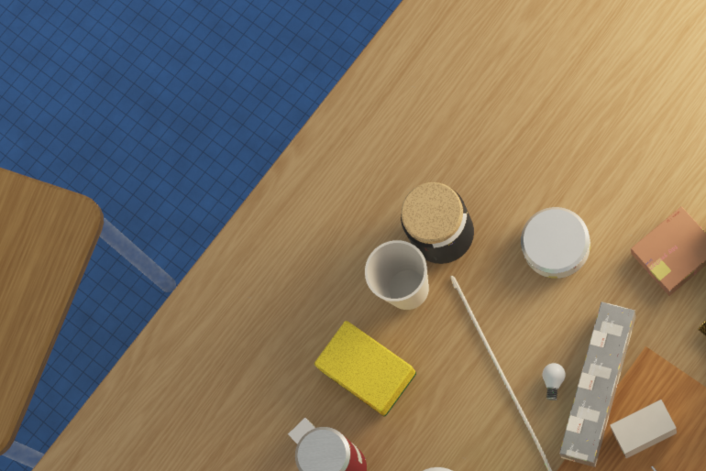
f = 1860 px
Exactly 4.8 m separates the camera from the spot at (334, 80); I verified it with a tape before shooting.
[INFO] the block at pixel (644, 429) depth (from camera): 3.1 m
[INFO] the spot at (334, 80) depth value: 4.8 m
